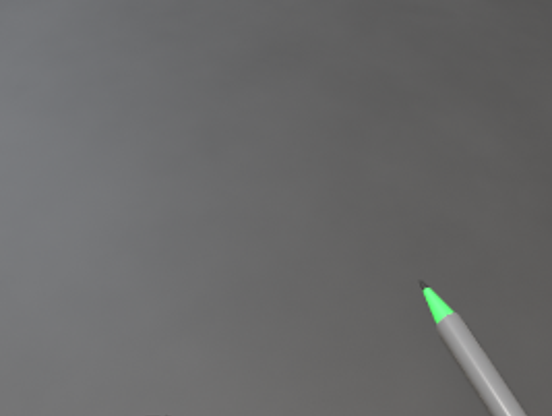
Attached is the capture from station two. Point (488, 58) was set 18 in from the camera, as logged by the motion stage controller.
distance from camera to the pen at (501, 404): 10 in
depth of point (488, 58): 18 in
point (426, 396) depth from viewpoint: 10 in
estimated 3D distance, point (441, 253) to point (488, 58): 8 in
